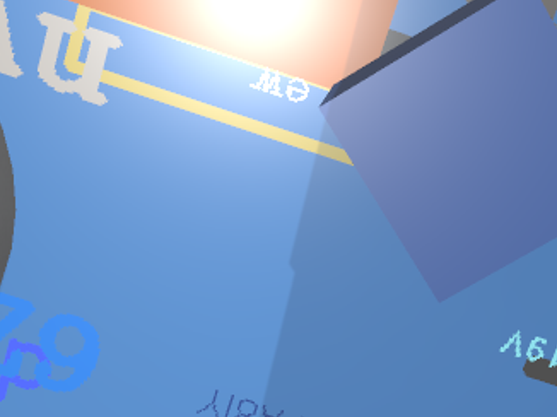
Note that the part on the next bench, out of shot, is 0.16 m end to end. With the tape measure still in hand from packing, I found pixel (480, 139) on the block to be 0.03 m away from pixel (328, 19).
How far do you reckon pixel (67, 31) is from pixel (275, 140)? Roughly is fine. 0.03 m
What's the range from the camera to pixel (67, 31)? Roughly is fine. 0.1 m
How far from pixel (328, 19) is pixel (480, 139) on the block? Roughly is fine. 0.03 m
